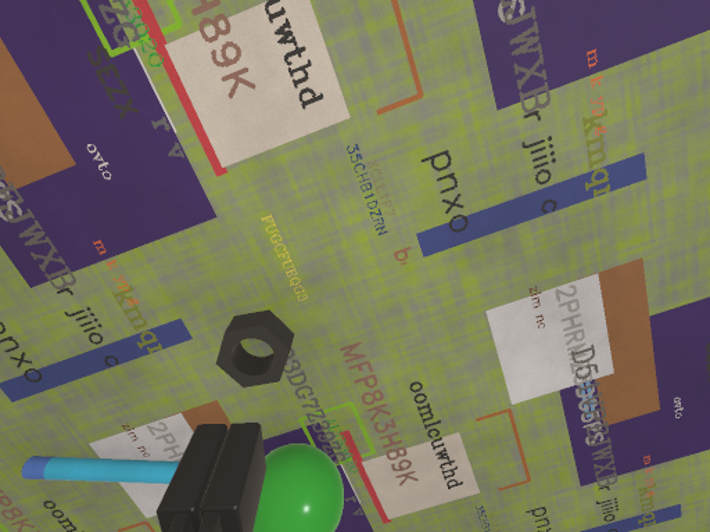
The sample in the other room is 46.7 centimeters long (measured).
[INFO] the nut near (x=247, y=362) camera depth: 19.6 centimeters
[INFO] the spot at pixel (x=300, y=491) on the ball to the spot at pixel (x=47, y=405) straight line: 14.9 centimeters
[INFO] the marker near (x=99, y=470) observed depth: 21.4 centimeters
